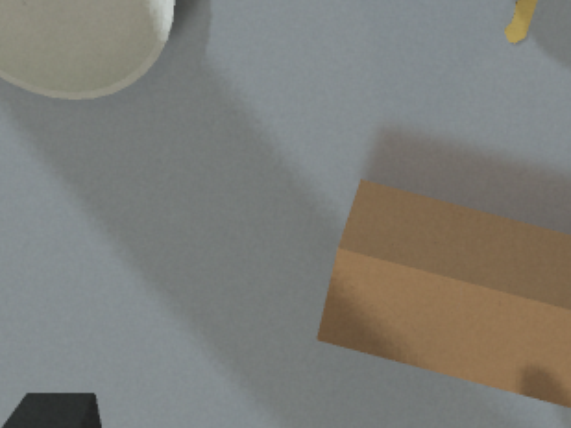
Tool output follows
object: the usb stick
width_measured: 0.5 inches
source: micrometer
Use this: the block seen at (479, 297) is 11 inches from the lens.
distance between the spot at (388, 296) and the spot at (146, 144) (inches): 3.8
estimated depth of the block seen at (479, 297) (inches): 11
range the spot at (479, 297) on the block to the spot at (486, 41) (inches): 2.9
